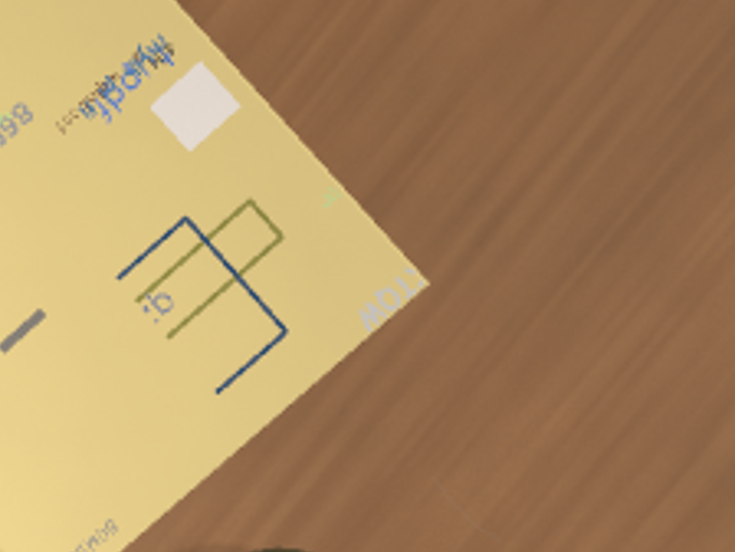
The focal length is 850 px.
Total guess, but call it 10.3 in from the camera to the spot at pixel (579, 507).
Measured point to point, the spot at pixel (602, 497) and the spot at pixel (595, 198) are 2.7 in apart.
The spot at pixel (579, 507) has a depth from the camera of 8.1 in.
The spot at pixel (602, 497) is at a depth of 8.2 in.
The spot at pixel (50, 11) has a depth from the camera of 7.4 in.
